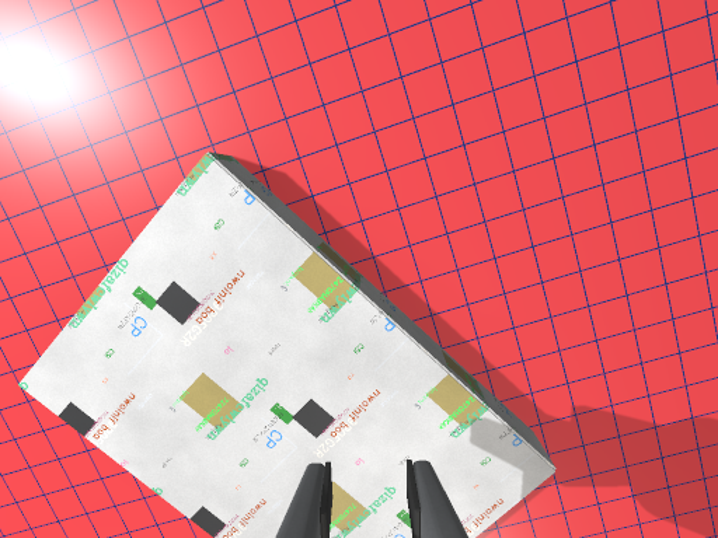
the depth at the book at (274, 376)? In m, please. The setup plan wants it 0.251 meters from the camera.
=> 0.193 meters
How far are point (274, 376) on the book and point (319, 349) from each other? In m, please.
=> 0.025 meters
